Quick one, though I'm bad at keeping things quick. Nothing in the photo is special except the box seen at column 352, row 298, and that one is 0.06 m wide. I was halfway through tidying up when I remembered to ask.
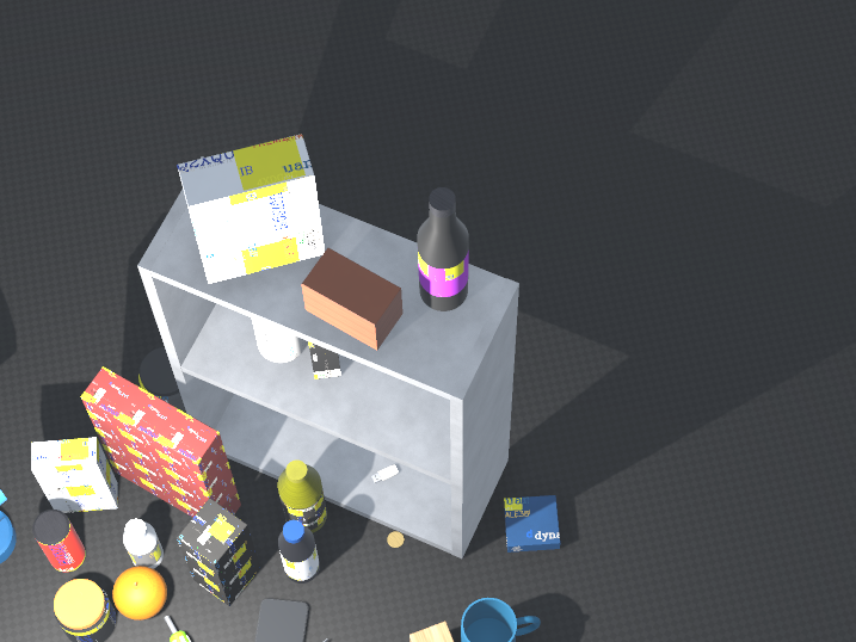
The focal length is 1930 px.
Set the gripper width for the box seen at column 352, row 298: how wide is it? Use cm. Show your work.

True size ≈ 6.0 cm (as stated)
Answer: 6.0 cm
